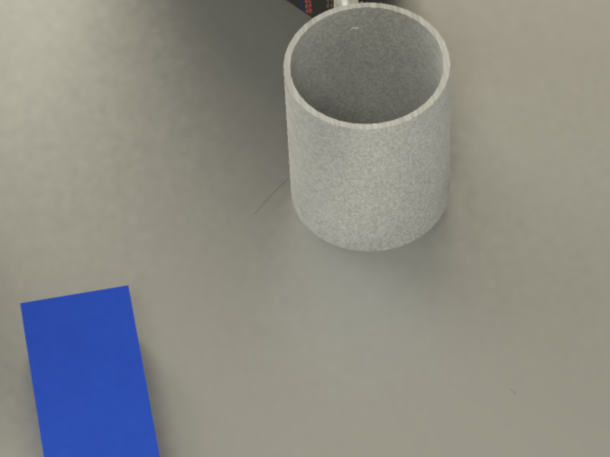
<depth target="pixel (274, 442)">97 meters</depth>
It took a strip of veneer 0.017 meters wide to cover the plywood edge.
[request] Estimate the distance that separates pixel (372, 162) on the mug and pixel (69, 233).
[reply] around 0.16 meters
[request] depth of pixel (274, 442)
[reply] About 1.39 meters, going by the photo. Is 97 meters a typo?
